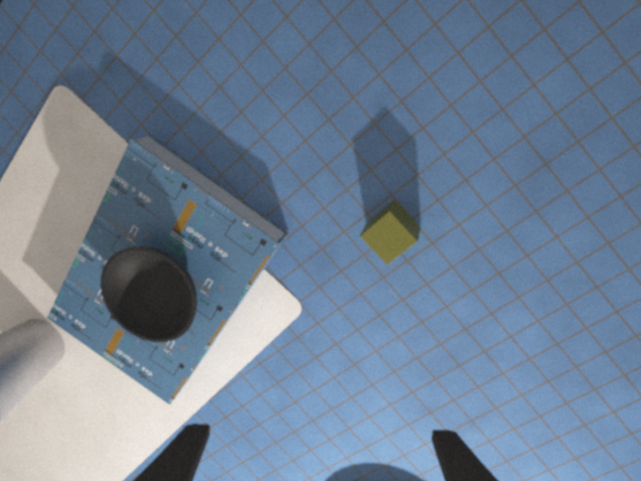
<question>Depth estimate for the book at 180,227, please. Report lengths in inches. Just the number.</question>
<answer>17.7</answer>
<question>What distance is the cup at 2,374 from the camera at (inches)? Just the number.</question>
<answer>19</answer>
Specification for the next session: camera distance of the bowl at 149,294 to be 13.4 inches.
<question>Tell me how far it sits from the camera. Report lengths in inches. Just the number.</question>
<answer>18.8</answer>
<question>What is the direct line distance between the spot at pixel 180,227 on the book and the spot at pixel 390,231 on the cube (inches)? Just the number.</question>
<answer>6.9</answer>
